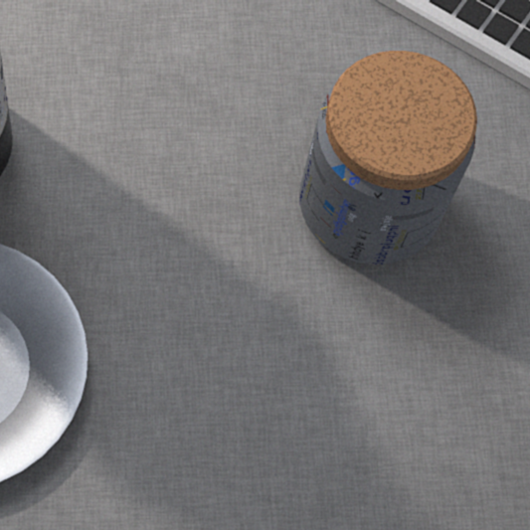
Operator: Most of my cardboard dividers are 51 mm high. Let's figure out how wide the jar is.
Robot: Looks like 81 mm.
